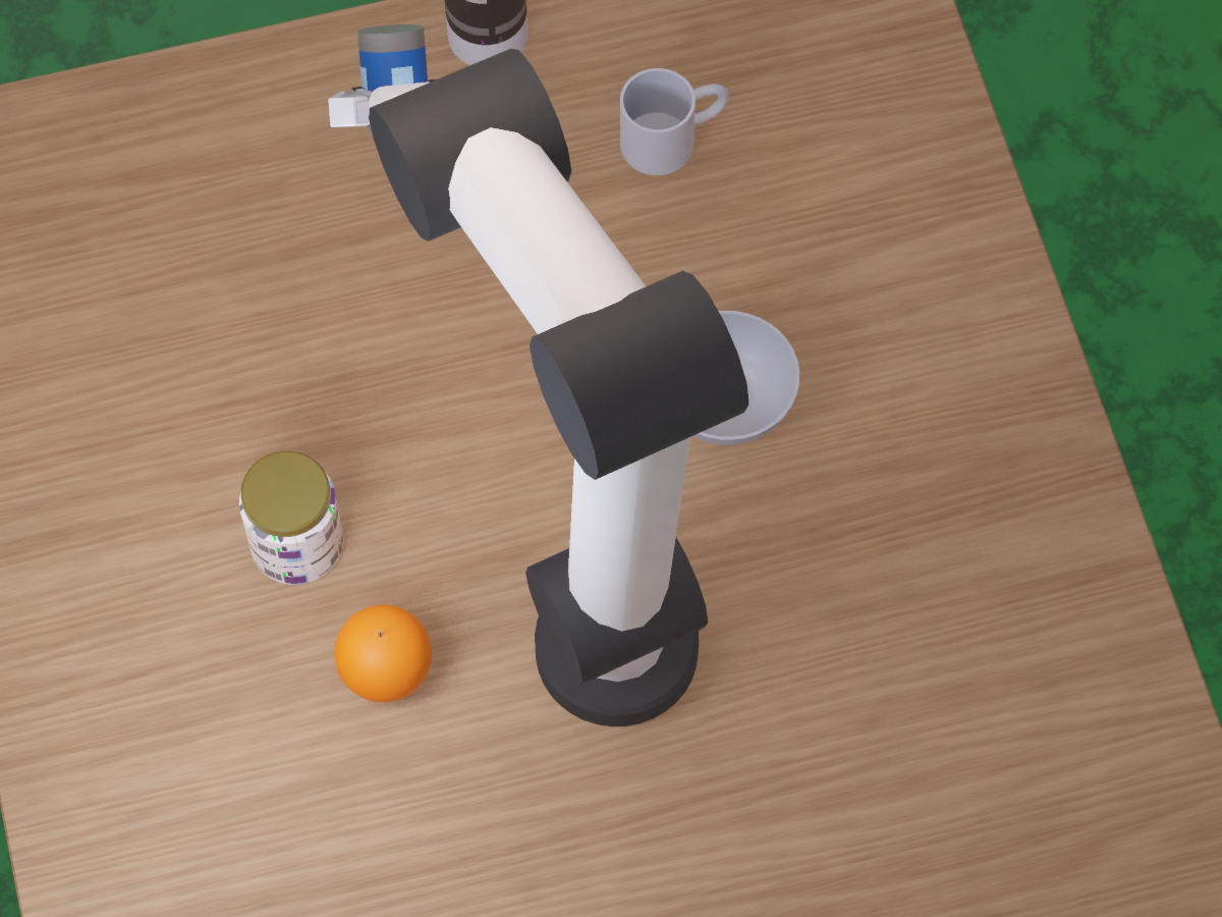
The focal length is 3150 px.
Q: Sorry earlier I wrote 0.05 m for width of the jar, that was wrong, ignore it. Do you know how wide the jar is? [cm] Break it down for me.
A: Depth: about 266.8 cm
Edge pixels: (244, 527), (337, 508)
Apparent size = sqrt((337 - 244)^2 + (527 - 508)^2) = 95 px
Actual size = depth * apparent size / focal length = 266.8 * 95 / 3150 = 8.0 cm
